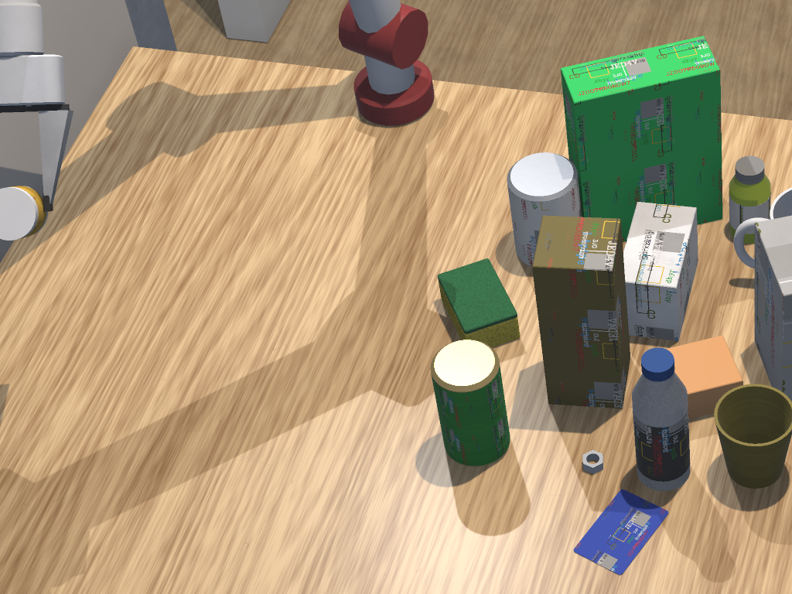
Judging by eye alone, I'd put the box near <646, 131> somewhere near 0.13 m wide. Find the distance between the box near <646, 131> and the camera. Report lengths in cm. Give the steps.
Physical size ≈ 16.0 cm
Edges: (569, 159), (721, 126)
Apparent size = √((721 − 569)² + (159 − 126)²) = 156 px
Focal length ≈ 1960 px
Depth = focal length × physical size ÷ apparent size = 1960 × 16.0 ÷ 156 = 201.0 cm
